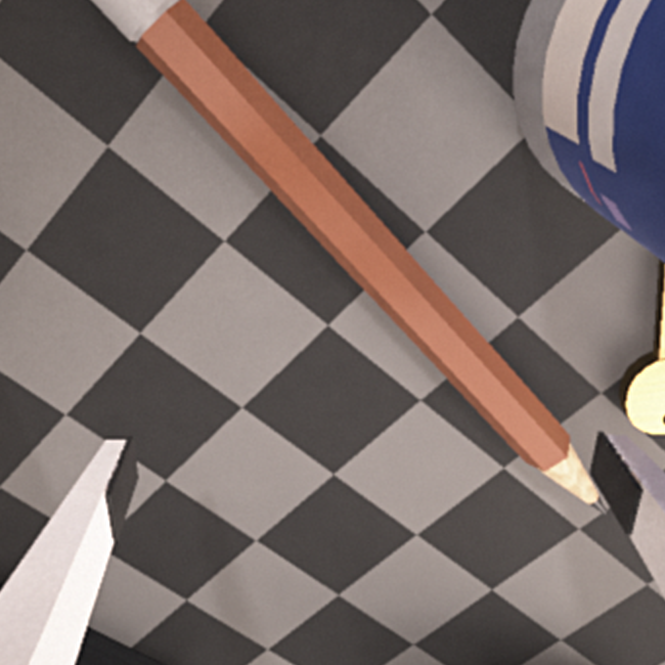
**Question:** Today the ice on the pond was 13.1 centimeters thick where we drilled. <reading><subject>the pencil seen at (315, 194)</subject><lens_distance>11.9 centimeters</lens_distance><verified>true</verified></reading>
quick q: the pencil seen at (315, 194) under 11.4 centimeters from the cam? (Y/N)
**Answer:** N

